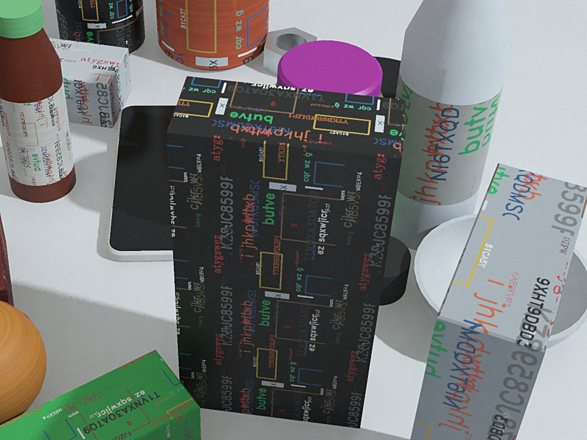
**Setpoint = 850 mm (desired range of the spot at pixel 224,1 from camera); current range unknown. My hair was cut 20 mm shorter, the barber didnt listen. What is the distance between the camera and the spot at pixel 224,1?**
721 mm

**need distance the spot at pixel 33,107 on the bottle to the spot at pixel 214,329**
201 mm

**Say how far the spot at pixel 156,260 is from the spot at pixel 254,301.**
158 mm

